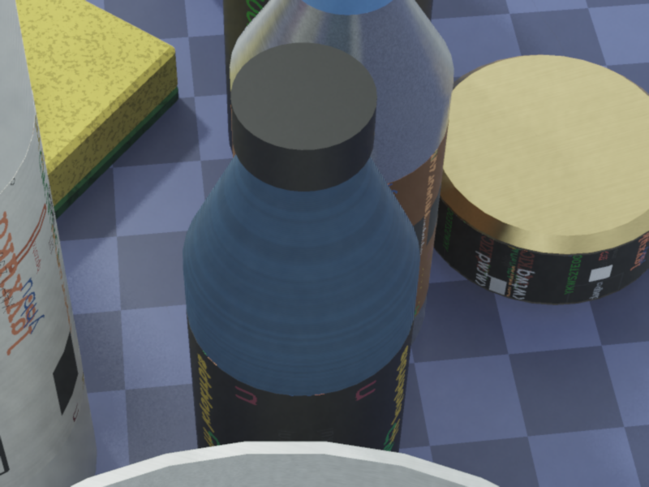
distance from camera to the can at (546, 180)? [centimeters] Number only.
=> 49.6
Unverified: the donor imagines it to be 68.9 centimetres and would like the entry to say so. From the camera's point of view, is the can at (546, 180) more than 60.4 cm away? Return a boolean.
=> False
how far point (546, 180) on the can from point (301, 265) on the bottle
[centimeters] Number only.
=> 17.7
